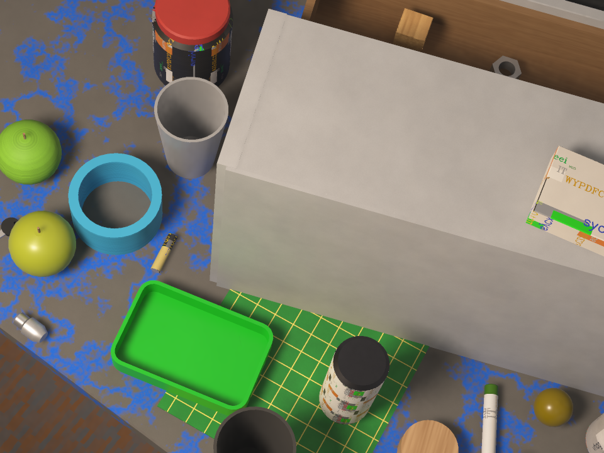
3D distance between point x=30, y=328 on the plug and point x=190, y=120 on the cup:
28.1 centimeters
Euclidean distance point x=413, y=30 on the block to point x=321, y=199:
23.1 centimeters
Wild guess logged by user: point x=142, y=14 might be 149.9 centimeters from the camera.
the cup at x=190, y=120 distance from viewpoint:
134.5 centimeters
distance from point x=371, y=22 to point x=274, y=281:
27.5 centimeters
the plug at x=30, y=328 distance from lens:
125.4 centimeters
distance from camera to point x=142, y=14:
143.2 centimeters
